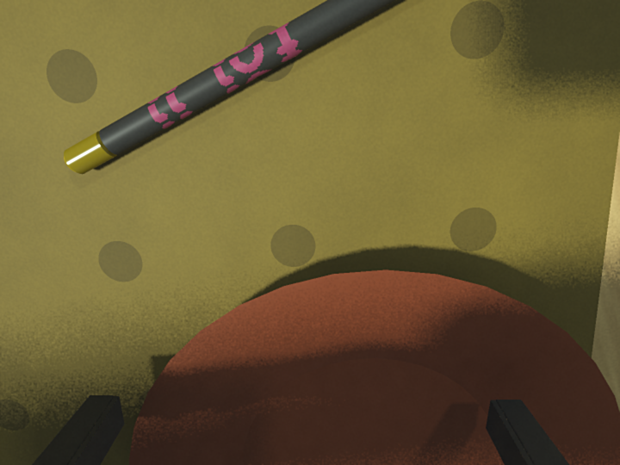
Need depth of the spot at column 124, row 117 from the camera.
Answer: Approximately 100 millimetres
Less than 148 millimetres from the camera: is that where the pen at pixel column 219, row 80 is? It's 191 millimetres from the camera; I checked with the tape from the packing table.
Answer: Nope
